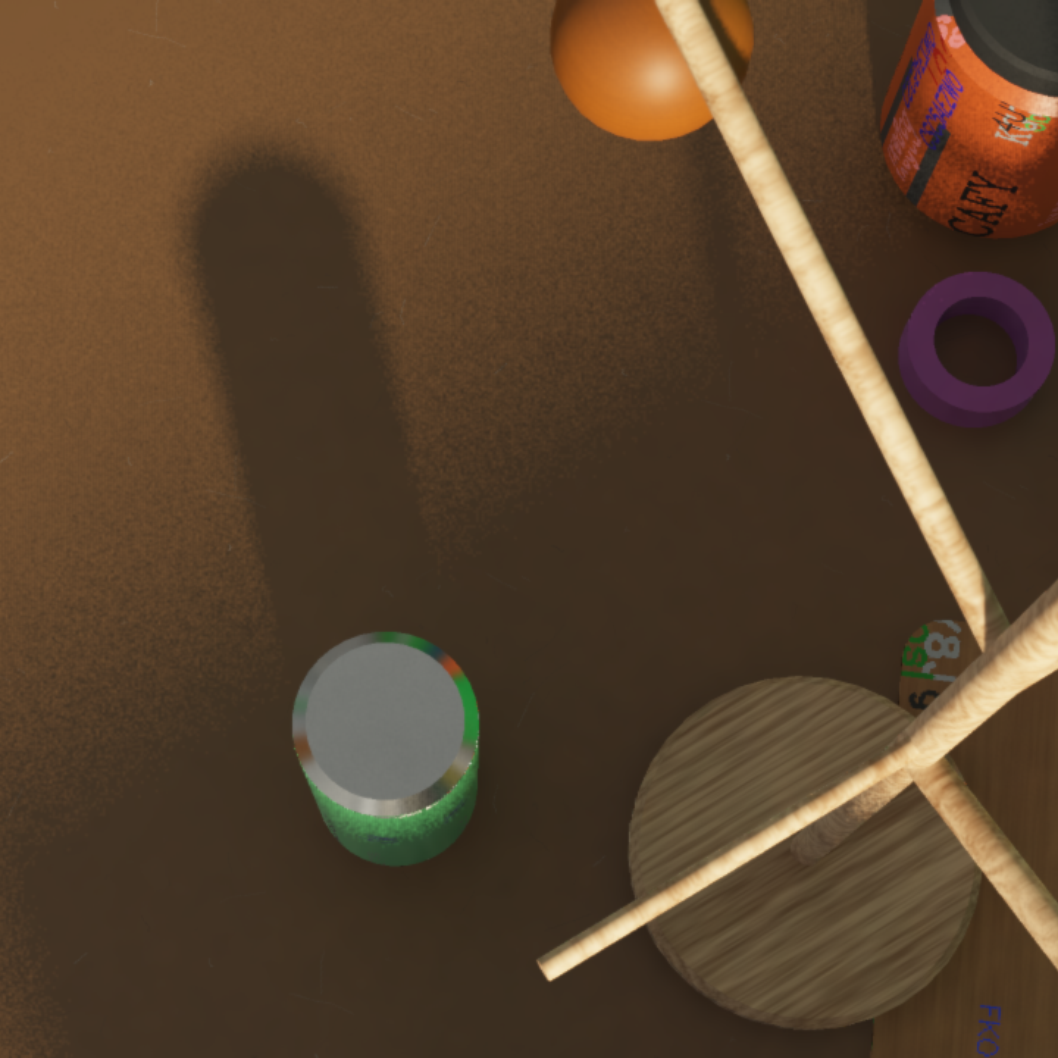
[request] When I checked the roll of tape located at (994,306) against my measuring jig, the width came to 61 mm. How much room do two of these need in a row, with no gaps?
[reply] 122 mm
